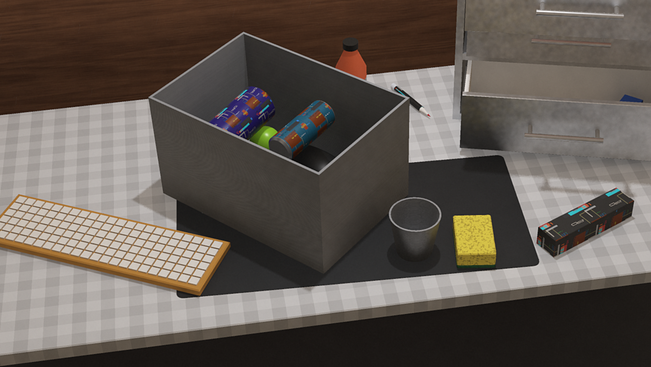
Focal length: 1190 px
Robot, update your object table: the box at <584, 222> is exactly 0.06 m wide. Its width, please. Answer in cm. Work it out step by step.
Real size ≈ 6.0 cm (your figure)
There's nothing to calculate: the width is 6.0 cm.
